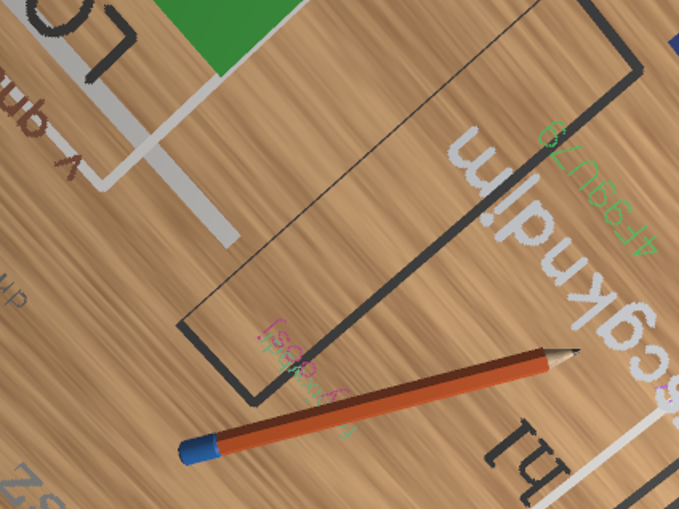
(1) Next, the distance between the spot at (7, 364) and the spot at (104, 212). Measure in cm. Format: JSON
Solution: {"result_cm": 5.7}
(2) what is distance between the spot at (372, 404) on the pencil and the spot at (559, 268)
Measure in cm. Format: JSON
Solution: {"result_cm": 6.9}
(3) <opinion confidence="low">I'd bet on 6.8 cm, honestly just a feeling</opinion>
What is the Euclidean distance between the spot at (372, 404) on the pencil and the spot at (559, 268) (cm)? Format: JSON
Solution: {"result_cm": 6.9}
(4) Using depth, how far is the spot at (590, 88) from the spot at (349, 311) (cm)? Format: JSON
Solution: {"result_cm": 9.4}
